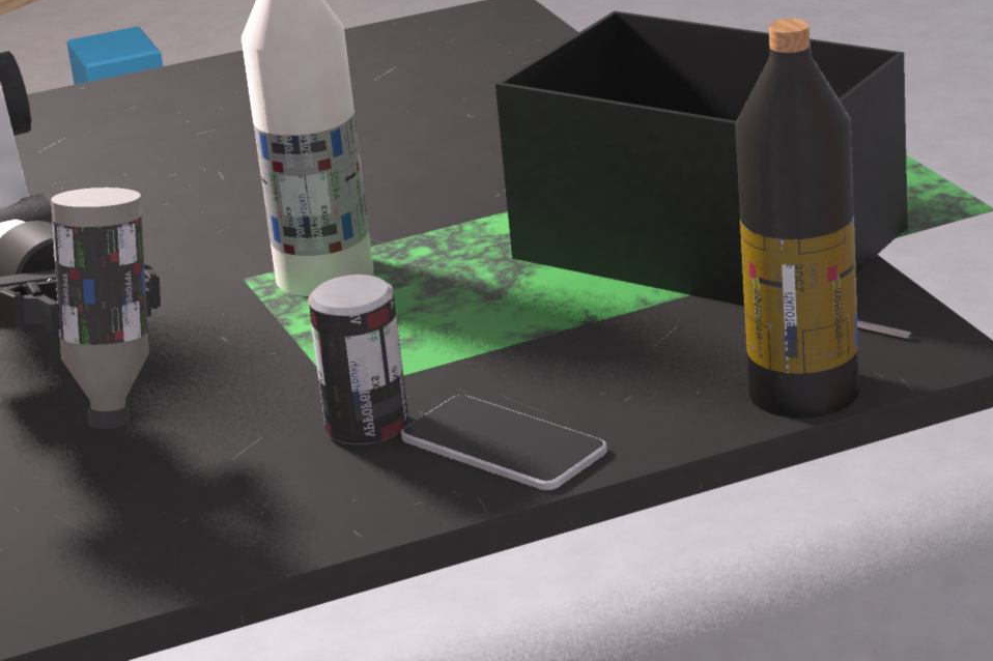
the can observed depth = 1.9 metres.
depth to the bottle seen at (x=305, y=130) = 2.11 metres.
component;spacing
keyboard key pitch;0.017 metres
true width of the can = 0.06 metres.
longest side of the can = 0.13 metres.
